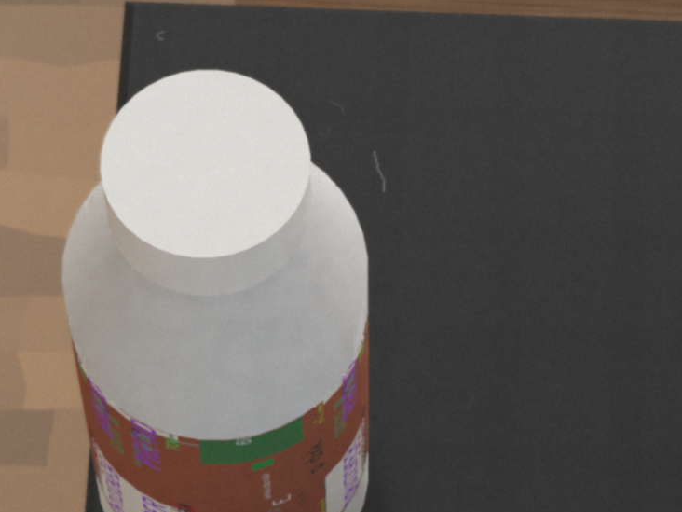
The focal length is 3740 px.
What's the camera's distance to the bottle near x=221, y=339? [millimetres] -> 547
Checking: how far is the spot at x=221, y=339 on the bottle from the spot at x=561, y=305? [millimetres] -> 120
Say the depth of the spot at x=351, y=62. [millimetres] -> 673
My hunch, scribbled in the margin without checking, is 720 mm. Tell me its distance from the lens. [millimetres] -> 673
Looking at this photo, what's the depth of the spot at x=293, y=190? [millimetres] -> 532
